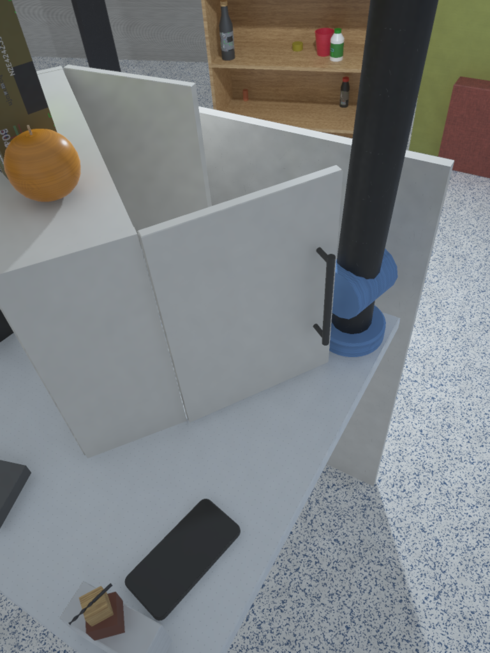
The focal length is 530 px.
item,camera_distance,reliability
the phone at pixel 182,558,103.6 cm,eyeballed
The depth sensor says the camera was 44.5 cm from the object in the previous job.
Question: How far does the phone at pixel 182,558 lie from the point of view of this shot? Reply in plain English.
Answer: About 68.3 cm from the camera.

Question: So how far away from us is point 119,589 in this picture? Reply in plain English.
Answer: Roughly 67.1 cm.

